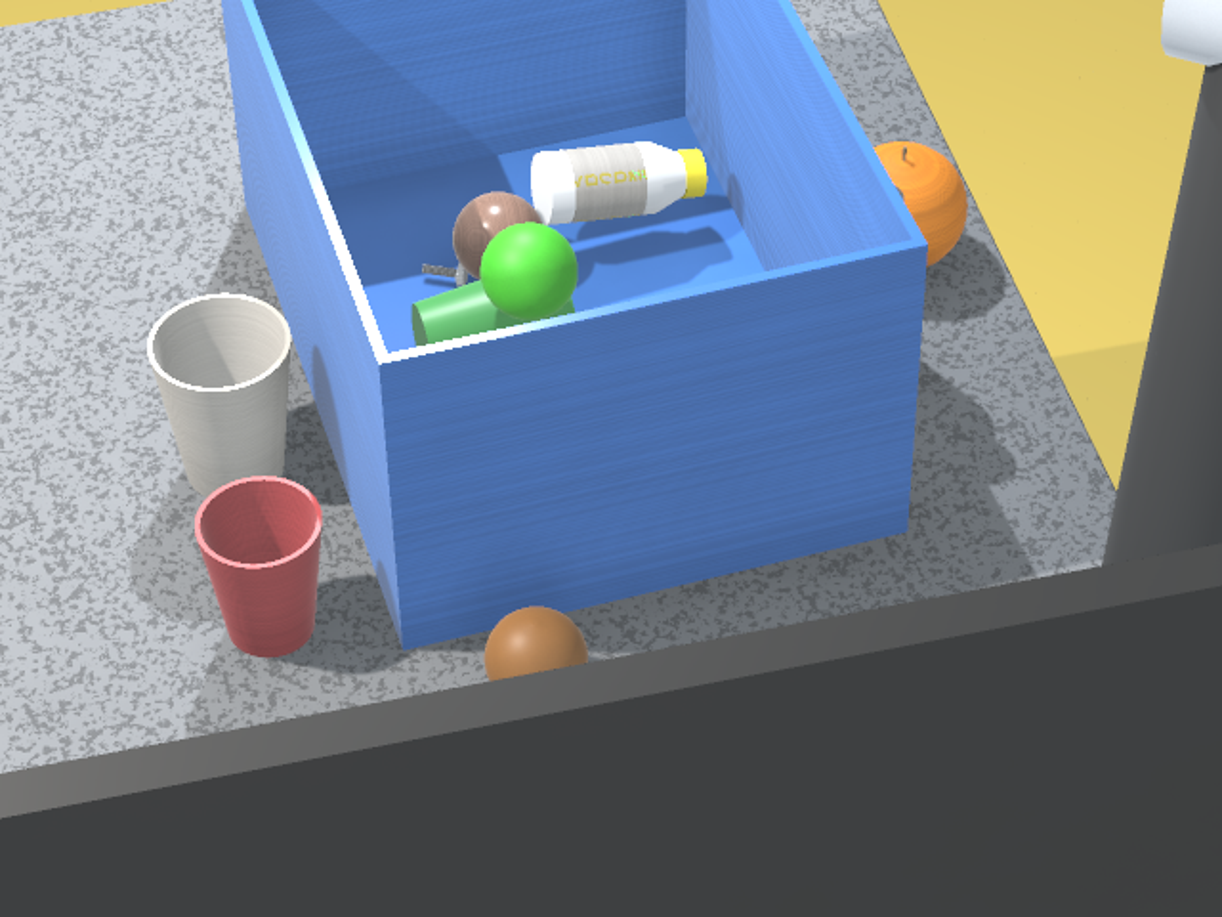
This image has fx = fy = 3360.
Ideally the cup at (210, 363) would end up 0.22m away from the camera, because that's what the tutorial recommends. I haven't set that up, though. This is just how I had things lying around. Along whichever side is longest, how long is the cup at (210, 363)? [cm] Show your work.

Depth ≈ 193.5 cm
Edge pixels: (205, 297), (257, 475)
Size in the image = √((257 - 205)² + (475 - 297)²) = 185 px
Real size = depth · size in the image / focal length = 193.5 · 185 / 3360 = 10.7 cm
